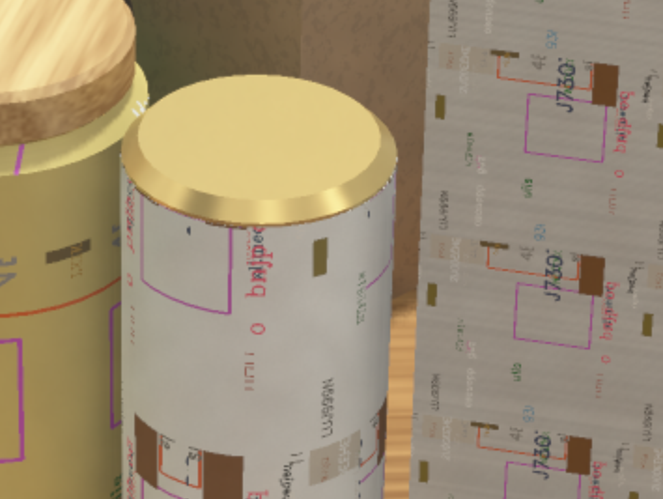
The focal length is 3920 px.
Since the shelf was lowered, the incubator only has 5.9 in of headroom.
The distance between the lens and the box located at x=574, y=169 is 35.7 in.
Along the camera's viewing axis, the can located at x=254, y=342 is 36.5 in out.
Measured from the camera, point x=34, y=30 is 37.5 in away.
